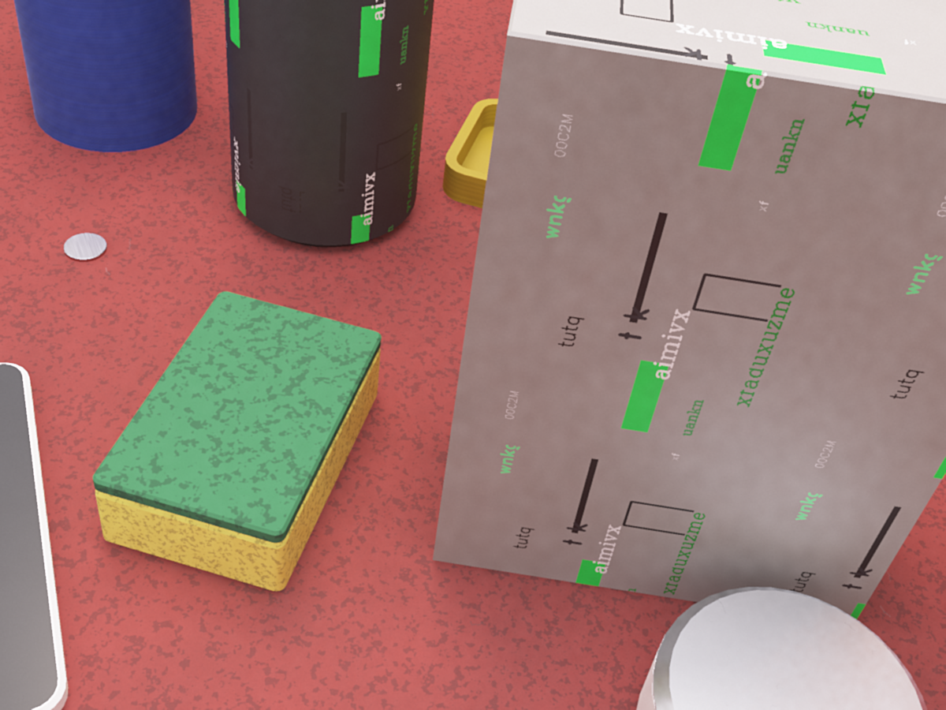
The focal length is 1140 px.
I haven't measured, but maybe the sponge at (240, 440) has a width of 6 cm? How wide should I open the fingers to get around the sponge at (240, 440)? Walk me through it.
Depth ≈ 40.6 cm
Endpoints: (150, 392), (335, 480)
Size in pixels = √((335 - 150)² + (480 - 392)²) = 205 px
Actual size = depth · size in pixels / focal length = 40.6 · 205 / 1140 = 7.3 cm
